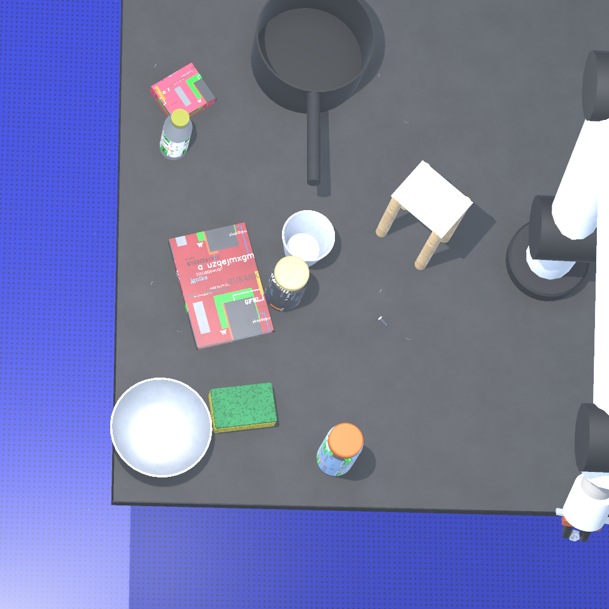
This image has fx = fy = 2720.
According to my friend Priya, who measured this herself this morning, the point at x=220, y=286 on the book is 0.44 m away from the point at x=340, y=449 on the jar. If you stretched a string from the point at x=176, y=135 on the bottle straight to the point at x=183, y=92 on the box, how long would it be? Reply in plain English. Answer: Straight line: 0.16 m.
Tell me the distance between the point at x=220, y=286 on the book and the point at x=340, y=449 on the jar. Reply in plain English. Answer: You said it's 0.44 m.
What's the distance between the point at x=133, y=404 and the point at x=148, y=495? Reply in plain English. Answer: 0.18 m
